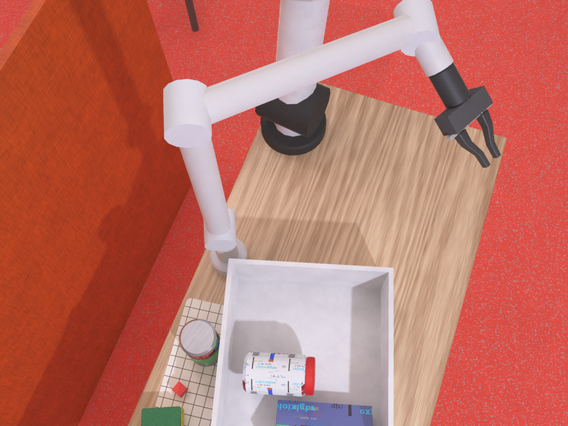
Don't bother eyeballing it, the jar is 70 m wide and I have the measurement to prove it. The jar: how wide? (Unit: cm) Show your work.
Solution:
70 m can't be right, so I'll go by the picture.
Depth ≈ 107.7 cm
Opposite edges: (277, 395), (280, 353)
Span in pixels = √((280 − 277)² + (395 − 353)²) = 42 px
Focal length ≈ 620 px
Actual span = depth × span in pixels / focal length = 107.7 × 42 / 620 = 7.3 cm
